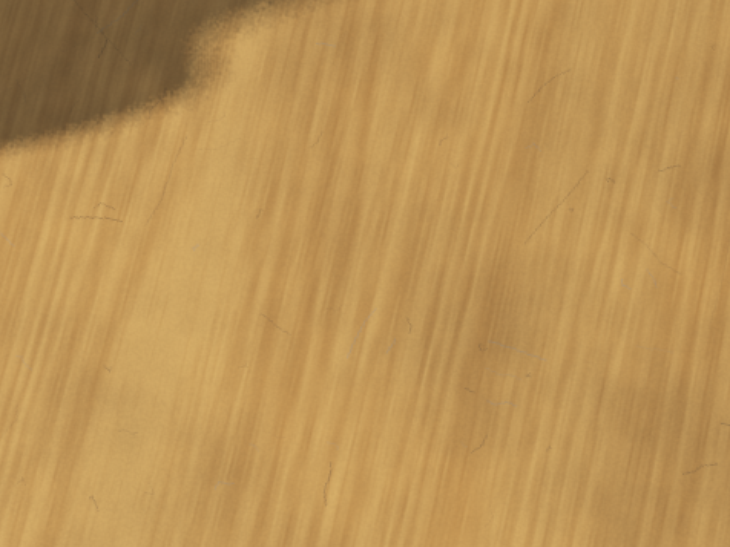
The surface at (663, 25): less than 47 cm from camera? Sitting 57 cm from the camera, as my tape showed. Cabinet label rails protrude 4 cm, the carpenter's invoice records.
no

